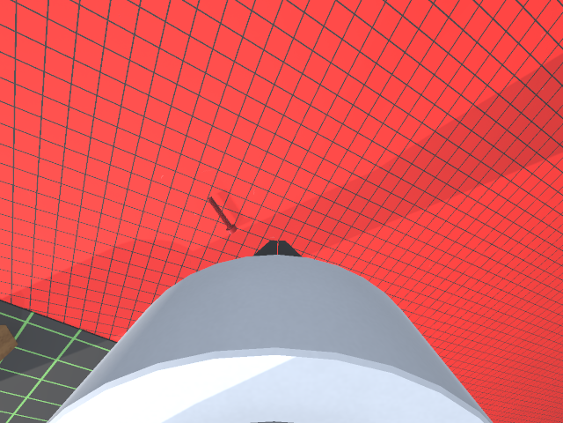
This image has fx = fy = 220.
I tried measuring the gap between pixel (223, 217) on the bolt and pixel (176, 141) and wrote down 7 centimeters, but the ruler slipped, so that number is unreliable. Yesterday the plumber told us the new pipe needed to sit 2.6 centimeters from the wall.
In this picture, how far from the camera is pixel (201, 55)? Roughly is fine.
12 centimeters
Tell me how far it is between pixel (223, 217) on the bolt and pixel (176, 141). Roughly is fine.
6 centimeters
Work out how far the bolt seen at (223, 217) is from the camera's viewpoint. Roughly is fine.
16 centimeters
